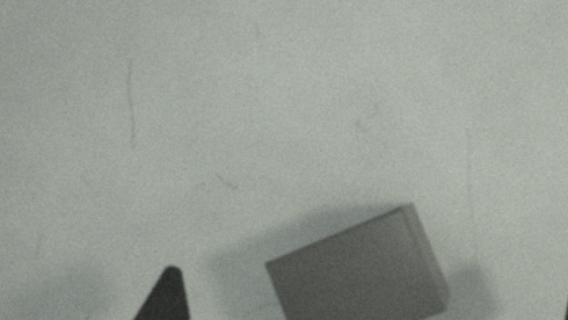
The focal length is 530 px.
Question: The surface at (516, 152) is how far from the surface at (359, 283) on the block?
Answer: approx. 6.1 cm

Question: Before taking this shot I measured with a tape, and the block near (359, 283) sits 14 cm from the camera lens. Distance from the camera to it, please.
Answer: 14 cm

